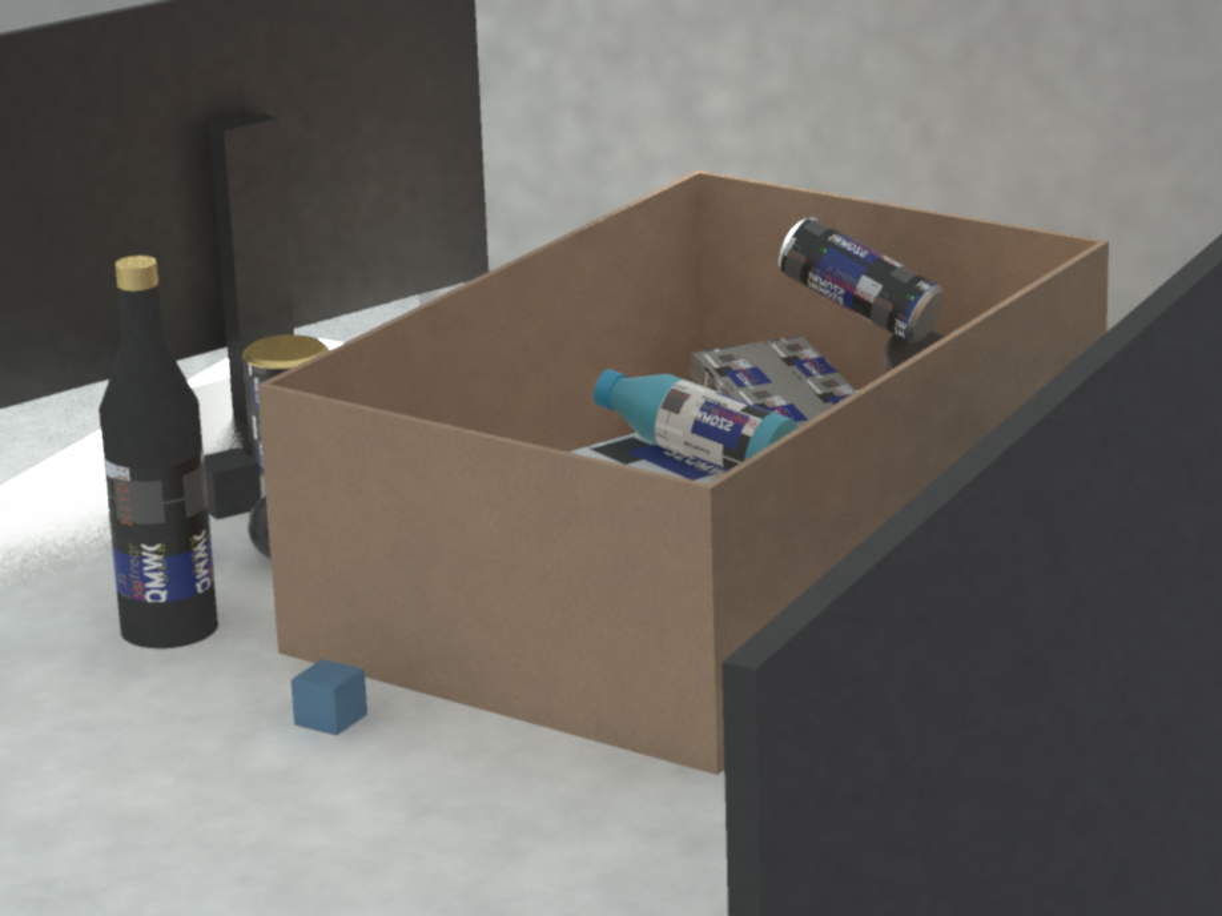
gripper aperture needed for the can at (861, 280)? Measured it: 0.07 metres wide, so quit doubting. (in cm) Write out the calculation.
Actual span = 7.0 cm, as given
No estimate is needed, so the answer is 7.0 cm.
